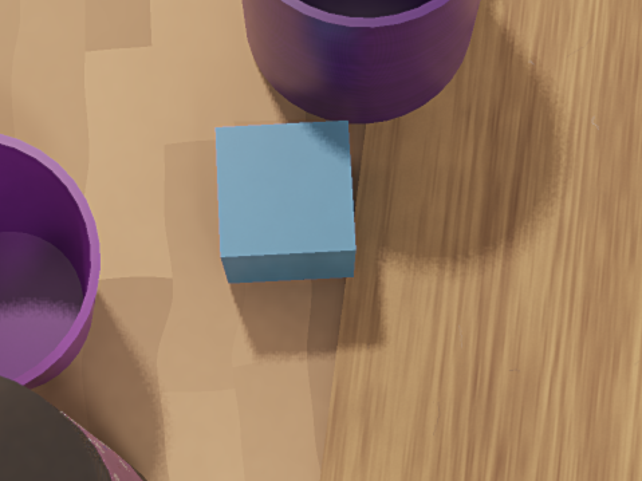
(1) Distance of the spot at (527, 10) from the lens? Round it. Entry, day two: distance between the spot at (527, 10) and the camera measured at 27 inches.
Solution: 27 inches.
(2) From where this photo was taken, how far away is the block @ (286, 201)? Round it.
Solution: Around 24 inches.
